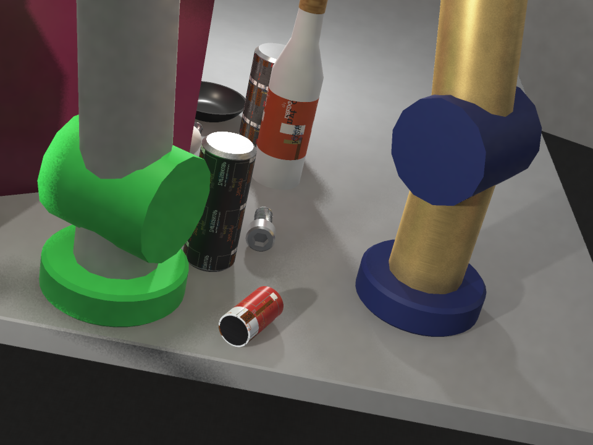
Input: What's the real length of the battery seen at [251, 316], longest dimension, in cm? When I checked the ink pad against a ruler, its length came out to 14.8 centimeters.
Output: 6.7
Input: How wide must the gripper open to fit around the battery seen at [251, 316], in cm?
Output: 3.2
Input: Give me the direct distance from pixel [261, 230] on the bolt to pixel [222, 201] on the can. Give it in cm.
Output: 9.3
